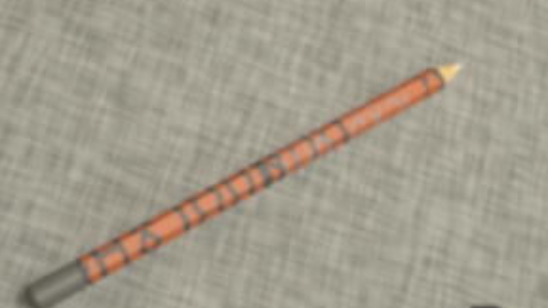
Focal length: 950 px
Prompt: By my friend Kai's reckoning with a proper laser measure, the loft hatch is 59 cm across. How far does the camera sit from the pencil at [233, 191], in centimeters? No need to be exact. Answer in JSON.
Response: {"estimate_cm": 25}

